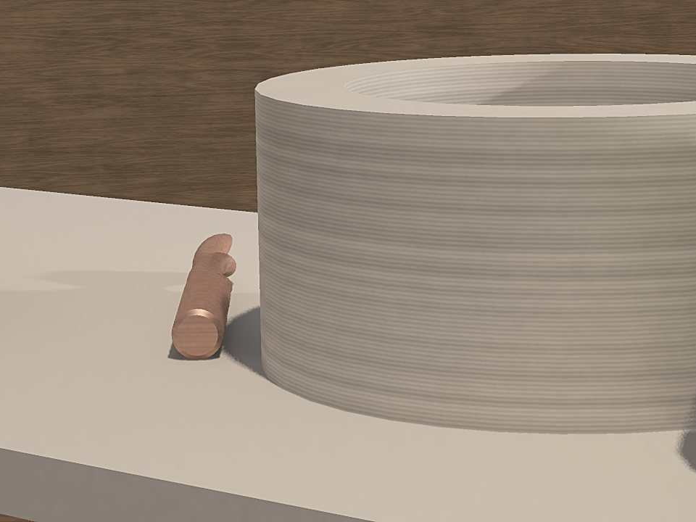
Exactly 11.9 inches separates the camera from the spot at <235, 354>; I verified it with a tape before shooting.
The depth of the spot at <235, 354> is 11.9 inches.
